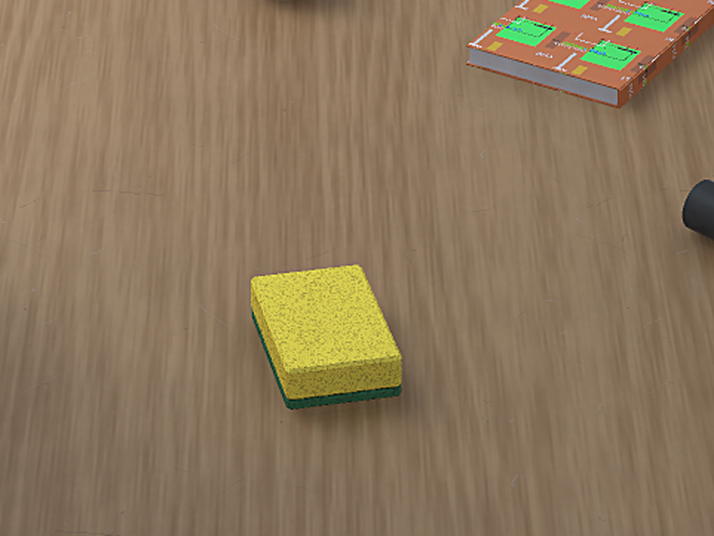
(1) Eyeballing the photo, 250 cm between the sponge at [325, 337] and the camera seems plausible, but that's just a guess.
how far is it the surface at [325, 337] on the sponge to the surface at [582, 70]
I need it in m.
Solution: 0.39
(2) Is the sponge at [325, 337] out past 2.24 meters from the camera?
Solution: No
